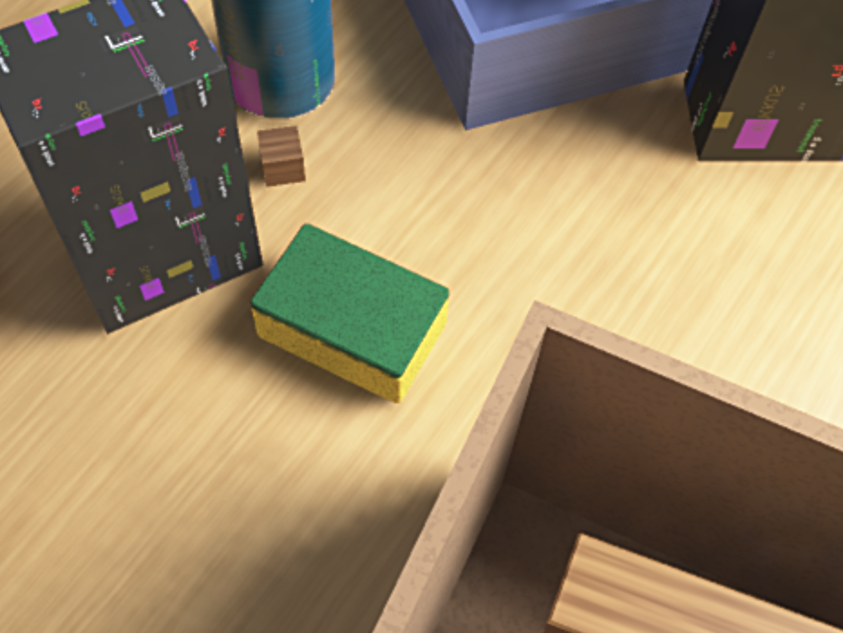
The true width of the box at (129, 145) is 9.1 cm.
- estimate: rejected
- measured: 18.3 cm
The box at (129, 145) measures 18.3 cm across.
